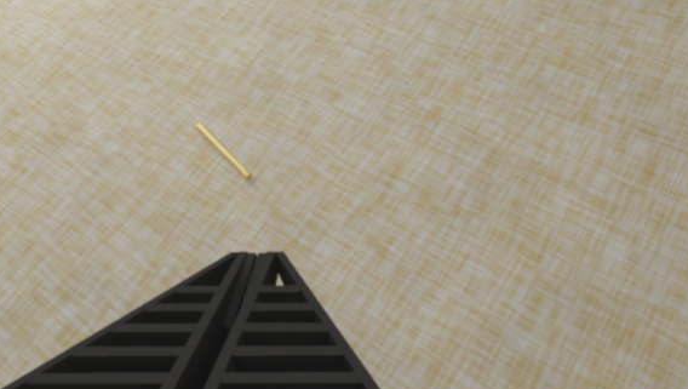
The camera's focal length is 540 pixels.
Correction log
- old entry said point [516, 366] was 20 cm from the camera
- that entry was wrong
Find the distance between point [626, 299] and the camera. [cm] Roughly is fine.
around 30 cm
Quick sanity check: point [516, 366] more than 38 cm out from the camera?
no
